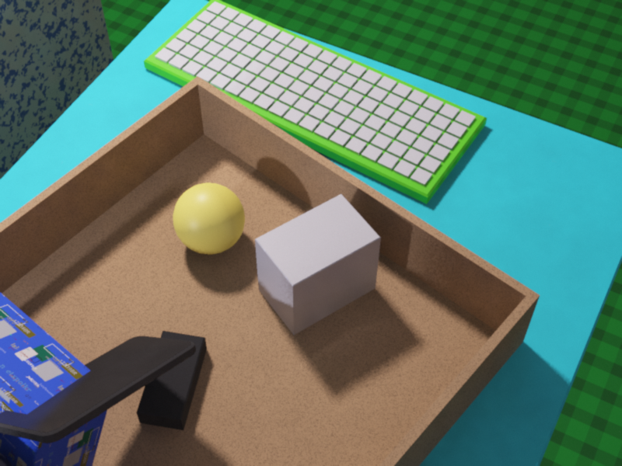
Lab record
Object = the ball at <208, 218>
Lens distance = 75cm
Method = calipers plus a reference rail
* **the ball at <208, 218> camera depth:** 75cm
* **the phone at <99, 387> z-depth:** 61.4cm
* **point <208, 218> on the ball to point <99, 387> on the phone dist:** 18.5cm
